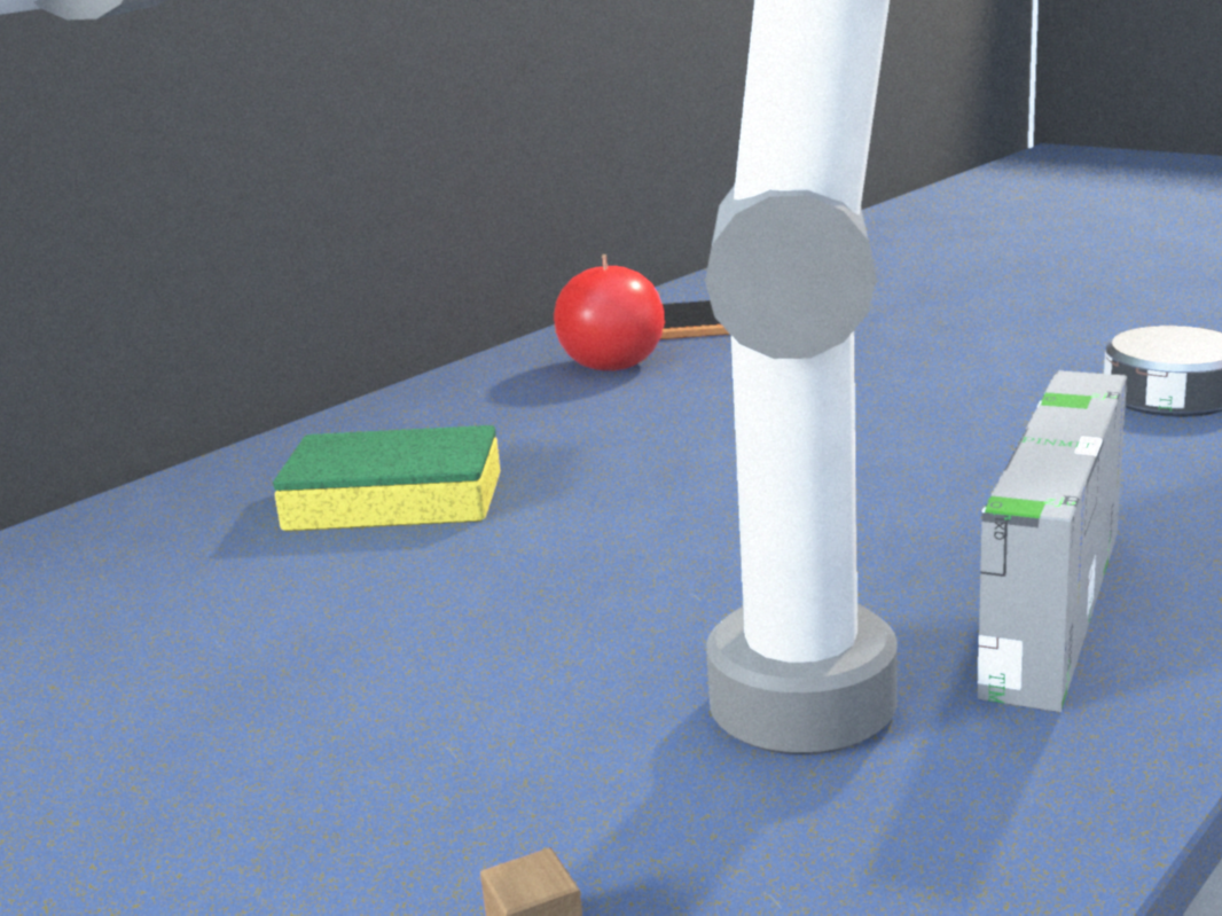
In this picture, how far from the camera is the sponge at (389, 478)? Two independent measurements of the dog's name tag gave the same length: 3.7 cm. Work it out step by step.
True size: about 12.4 cm
Endpoints: (273, 484), (498, 472)
Size in pixels = sqrt((498 - 273)^2 + (484 - 472)^2) = 225 px
Focal length: about 1440 px
Distance = focal length * true size / size in pixels = 1440 * 12.4 / 225 = 79.4 cm
